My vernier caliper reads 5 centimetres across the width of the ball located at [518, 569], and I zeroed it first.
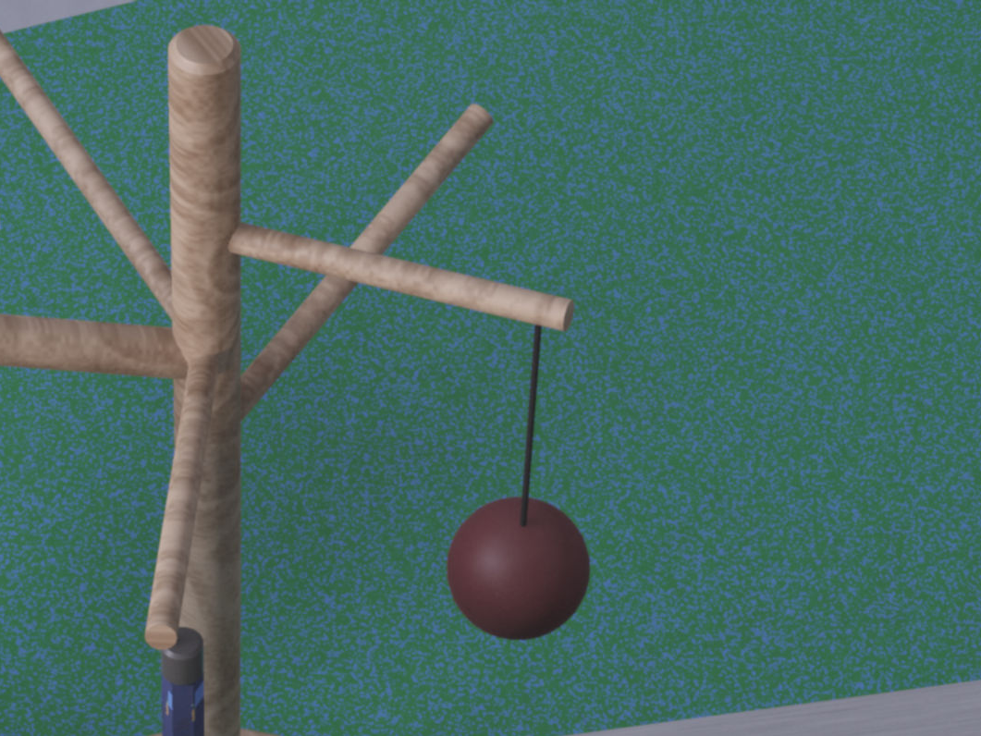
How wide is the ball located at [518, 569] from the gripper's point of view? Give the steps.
True size = 5.0 cm (as stated)
There's nothing to calculate: the width is 5.0 cm.
